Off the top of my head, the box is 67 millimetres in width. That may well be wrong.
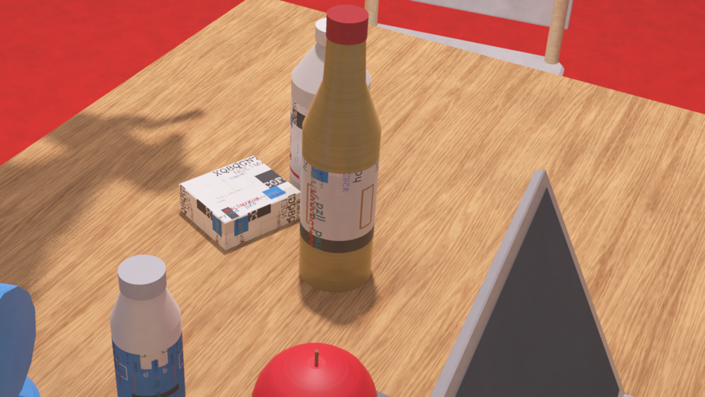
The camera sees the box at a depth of 919 millimetres.
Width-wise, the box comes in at 90 millimetres.
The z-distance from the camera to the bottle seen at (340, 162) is 802 millimetres.
